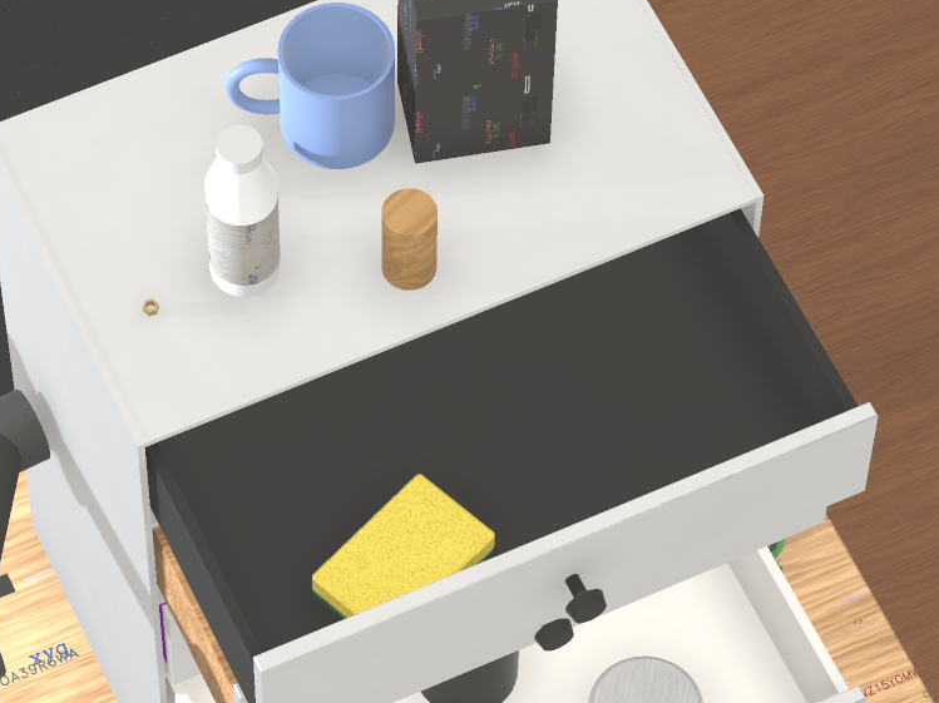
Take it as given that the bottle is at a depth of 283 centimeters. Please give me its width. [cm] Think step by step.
Distance from the camera = 283.0 cm (from the question)
Endpoints: (207, 213), (277, 209)
Size in the image = sqrt((277 - 207)^2 + (213 - 209)^2) = 70 px
Focal length ≈ 4780 px
Real size = distance from the camera * size in the image / focal length = 283.0 * 70 / 4780 = 4.1 cm
